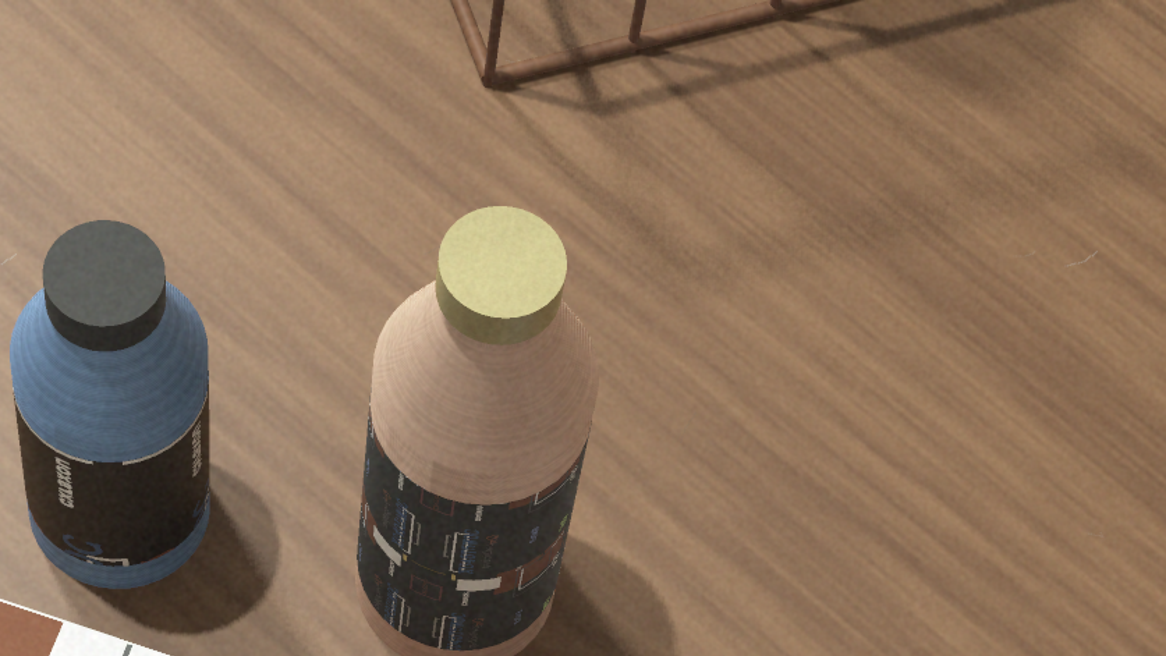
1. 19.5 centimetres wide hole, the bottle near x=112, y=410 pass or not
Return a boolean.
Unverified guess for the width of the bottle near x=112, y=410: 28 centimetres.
True.
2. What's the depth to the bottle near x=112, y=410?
84.2 centimetres.
